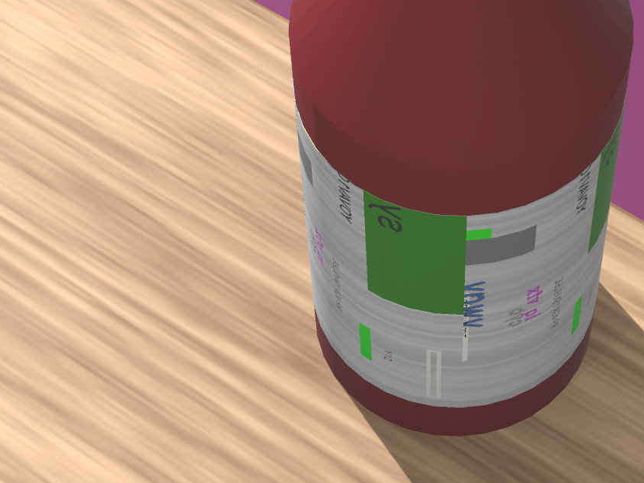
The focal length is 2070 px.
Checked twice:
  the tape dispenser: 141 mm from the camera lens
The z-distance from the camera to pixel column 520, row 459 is 469 mm.
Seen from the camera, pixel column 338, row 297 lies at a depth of 443 mm.
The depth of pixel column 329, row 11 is 381 mm.
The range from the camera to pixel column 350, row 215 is 407 mm.
